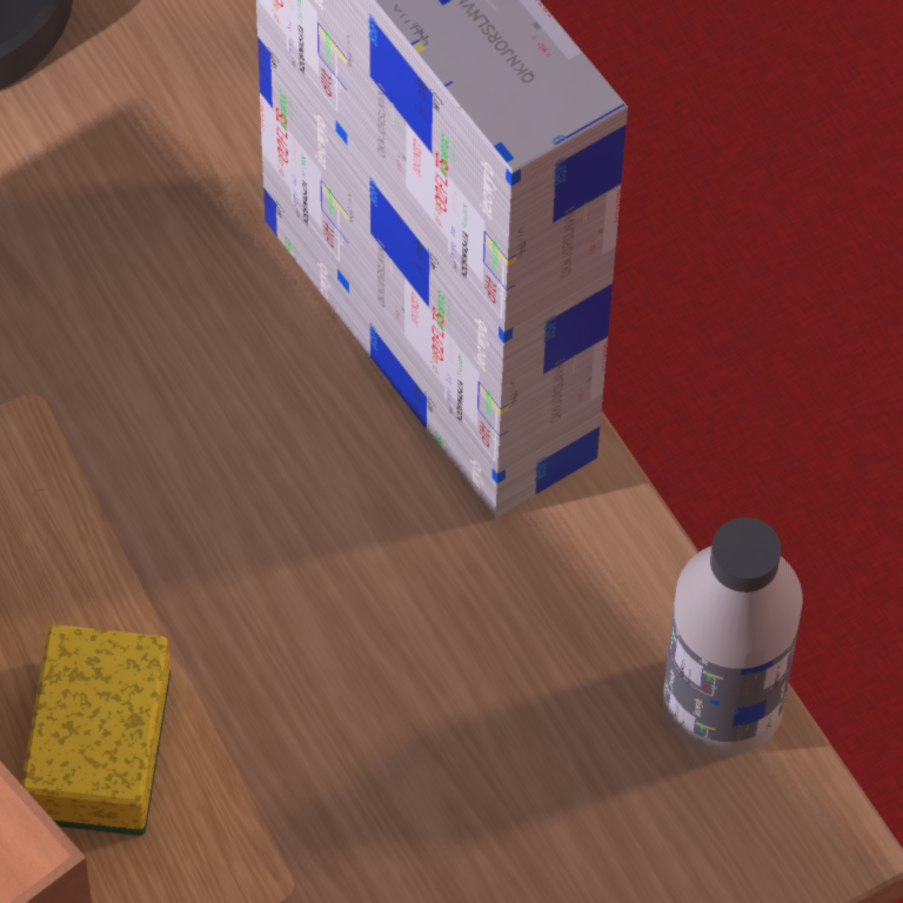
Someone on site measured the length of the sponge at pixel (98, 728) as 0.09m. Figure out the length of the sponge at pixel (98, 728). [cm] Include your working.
True span ≈ 9.0 cm, as given
Answer: 9.0 cm
